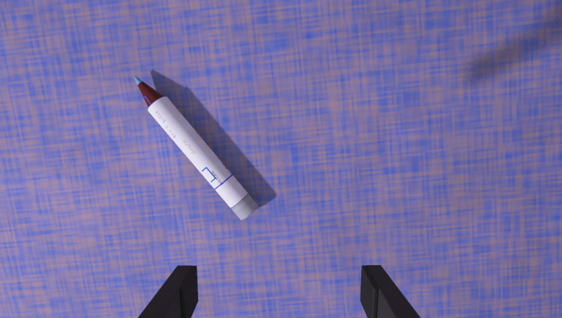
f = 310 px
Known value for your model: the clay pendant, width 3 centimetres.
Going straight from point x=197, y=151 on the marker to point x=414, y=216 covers 18 centimetres.
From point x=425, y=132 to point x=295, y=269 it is 16 centimetres.
